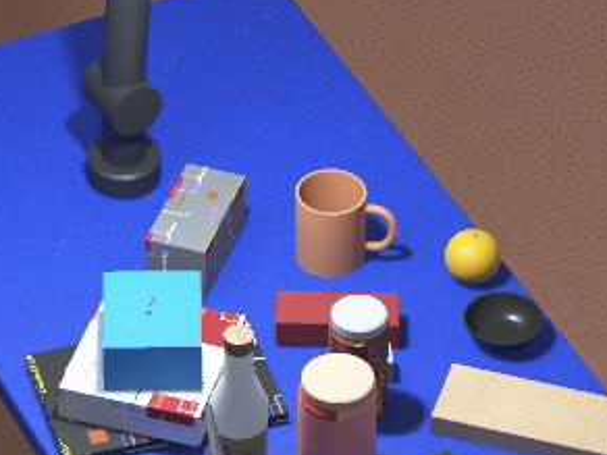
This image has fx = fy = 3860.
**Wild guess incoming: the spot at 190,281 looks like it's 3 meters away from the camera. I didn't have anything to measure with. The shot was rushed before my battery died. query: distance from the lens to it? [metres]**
4.08 meters

